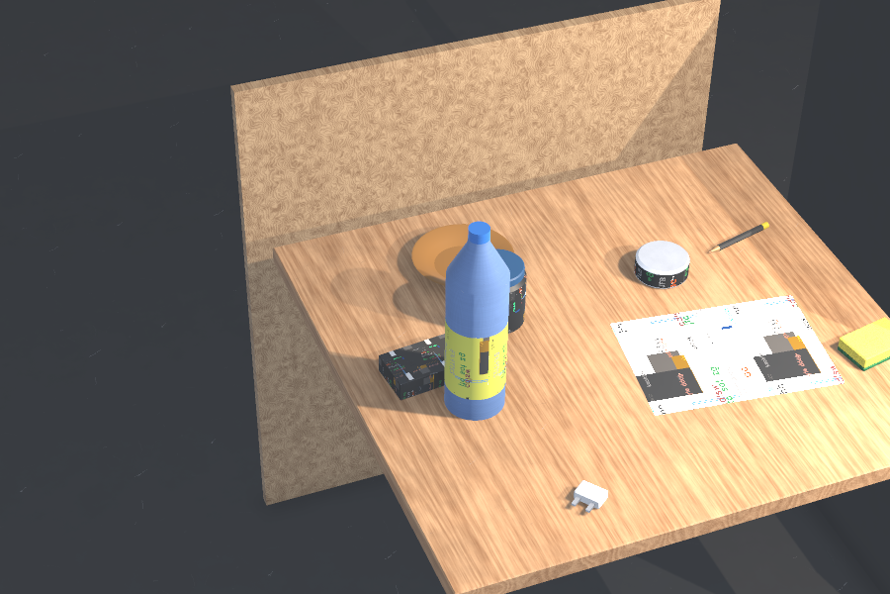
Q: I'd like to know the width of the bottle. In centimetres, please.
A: about 9 cm
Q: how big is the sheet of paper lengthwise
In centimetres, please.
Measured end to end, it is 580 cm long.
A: That 580 cm doesn't fit this picture. I'd estimate 29 cm.
